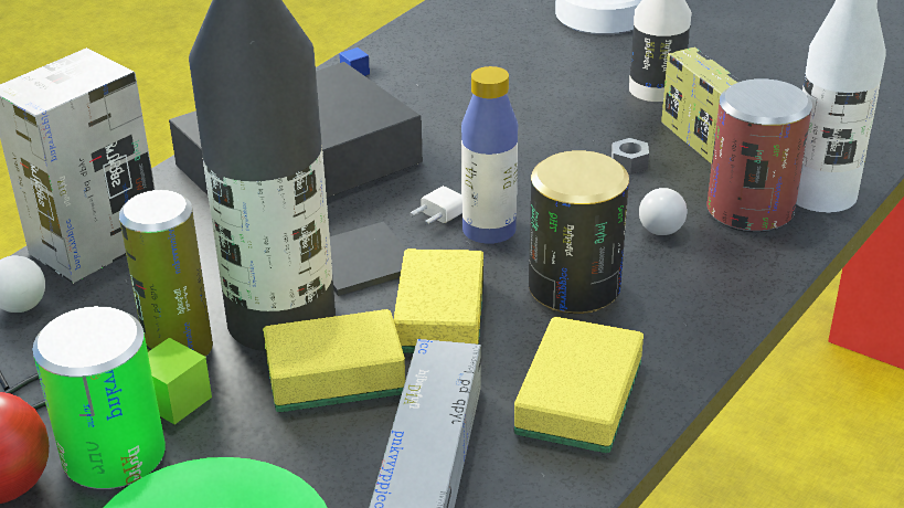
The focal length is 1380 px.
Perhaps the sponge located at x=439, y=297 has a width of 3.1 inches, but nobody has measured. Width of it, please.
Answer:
2.6 inches
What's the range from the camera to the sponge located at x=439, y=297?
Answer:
42.2 inches
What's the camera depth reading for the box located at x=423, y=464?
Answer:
35.8 inches
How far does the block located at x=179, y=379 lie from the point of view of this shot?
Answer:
39.4 inches
